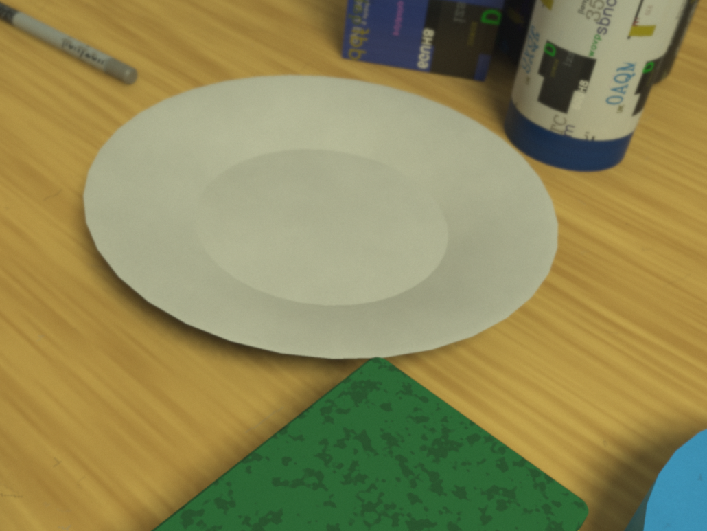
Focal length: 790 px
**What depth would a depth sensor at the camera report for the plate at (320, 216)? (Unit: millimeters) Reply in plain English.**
It's about 271 mm away.

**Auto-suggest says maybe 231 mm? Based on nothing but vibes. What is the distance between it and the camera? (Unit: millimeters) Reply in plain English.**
Its depth is about 271 mm.

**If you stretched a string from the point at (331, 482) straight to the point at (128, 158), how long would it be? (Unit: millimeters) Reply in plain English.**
approx 146 mm

